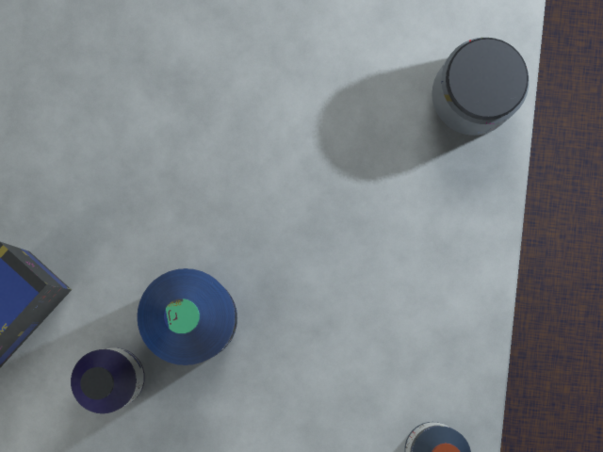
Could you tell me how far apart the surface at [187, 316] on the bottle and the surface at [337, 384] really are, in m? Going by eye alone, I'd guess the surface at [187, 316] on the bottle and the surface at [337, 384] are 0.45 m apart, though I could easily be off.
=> 0.35
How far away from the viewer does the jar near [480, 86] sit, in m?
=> 1.69
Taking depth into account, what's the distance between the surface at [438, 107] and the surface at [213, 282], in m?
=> 0.36
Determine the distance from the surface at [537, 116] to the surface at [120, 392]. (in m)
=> 1.22
